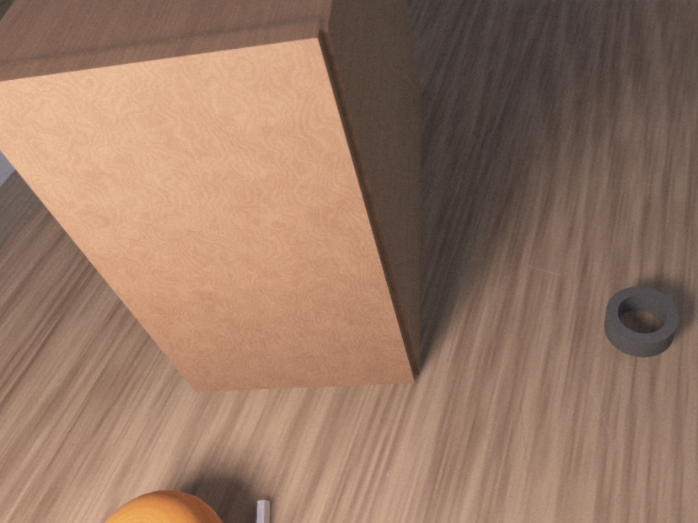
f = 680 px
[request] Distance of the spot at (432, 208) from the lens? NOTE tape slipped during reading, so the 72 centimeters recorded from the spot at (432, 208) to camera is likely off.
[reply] 60 centimeters
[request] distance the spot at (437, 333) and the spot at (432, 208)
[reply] 13 centimeters
